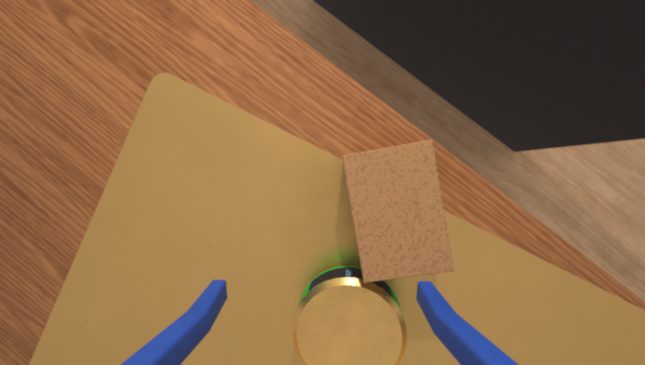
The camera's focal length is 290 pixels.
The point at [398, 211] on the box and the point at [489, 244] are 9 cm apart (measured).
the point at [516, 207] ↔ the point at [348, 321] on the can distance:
15.1 cm
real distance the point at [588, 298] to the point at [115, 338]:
38.7 cm
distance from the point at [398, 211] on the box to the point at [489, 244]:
9 cm
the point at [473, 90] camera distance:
85 cm
